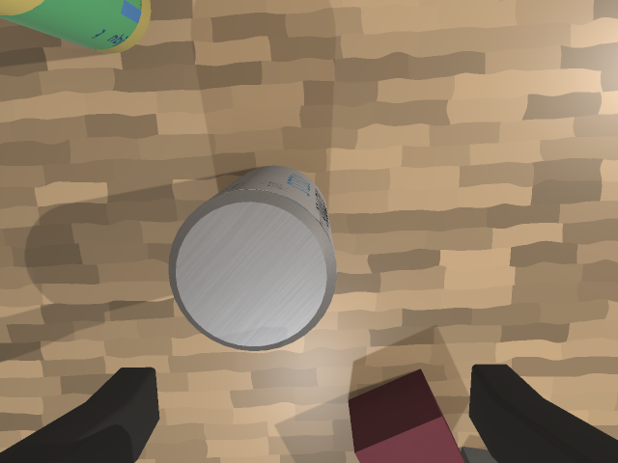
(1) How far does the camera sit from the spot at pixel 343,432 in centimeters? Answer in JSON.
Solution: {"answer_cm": 33.5}
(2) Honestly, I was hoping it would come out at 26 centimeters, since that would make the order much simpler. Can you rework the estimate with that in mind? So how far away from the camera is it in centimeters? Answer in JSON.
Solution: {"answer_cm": 33.5}
